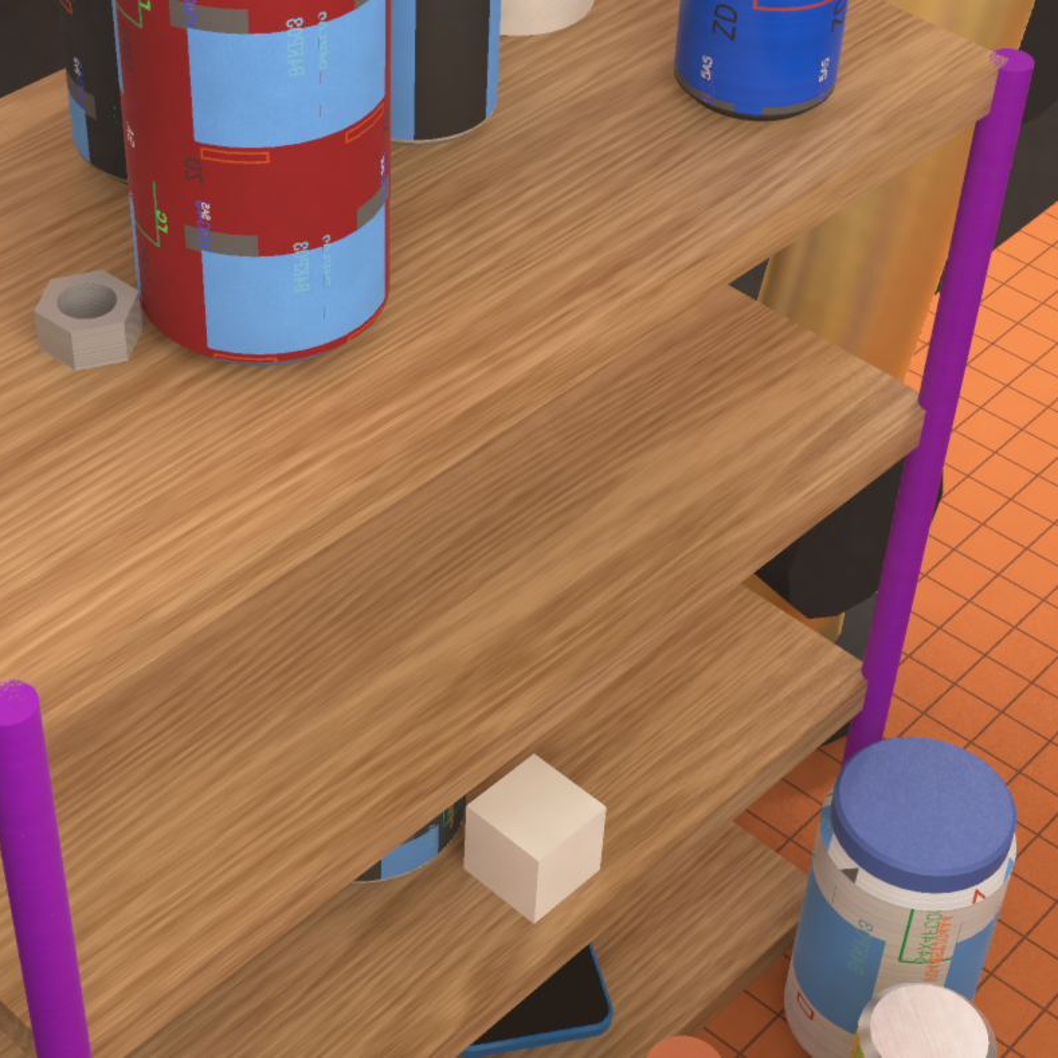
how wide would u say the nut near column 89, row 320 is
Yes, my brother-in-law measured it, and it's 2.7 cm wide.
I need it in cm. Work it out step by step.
True size ≈ 2.7 cm (your figure)
So the width is 2.7 cm.
